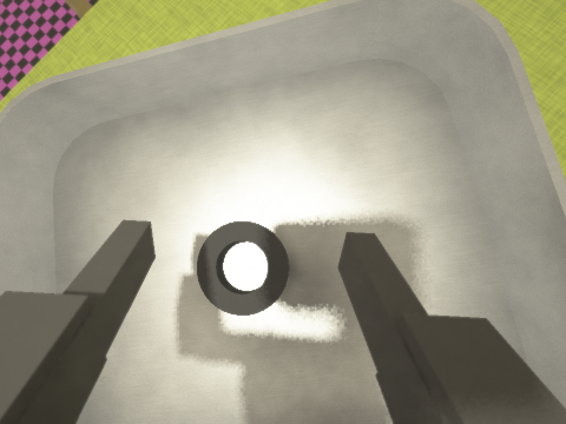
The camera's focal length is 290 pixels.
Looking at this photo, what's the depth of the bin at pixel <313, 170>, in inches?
7.9 inches
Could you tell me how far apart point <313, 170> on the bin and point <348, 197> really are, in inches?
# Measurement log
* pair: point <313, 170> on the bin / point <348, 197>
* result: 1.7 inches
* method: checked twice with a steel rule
1.7 inches
